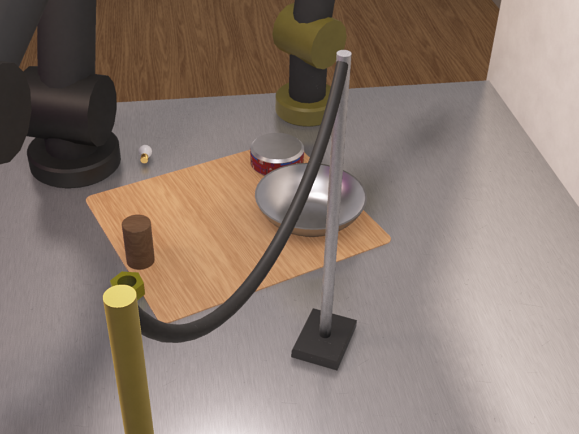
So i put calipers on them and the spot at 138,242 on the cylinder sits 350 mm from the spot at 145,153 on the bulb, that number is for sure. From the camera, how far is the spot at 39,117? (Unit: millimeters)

It's 1594 mm away.

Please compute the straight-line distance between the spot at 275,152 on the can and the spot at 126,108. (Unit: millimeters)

430 mm

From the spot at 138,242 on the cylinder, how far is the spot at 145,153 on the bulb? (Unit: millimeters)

Straight line: 350 mm.

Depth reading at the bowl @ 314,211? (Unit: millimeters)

That's 1610 mm.

